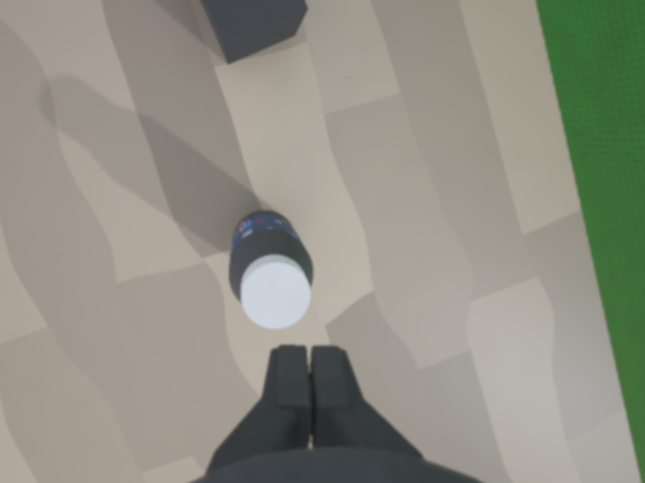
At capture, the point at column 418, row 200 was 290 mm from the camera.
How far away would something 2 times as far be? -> It works out to 580 mm.
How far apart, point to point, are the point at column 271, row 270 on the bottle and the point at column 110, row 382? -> It comes to 178 mm.
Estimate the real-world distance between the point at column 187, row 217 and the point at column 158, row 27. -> I get 114 mm.
